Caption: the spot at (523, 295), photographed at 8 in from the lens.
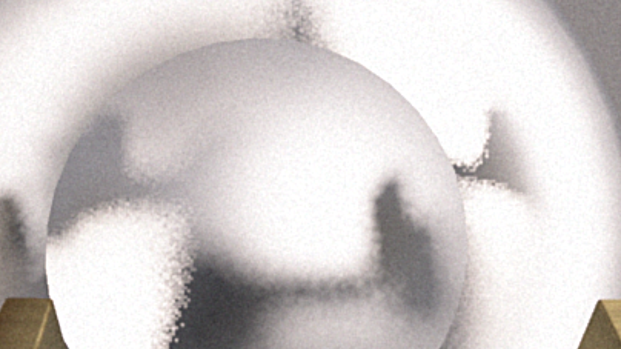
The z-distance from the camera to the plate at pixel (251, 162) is 8 in.
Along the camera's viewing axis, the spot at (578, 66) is 8 in out.
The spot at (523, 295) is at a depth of 8 in.
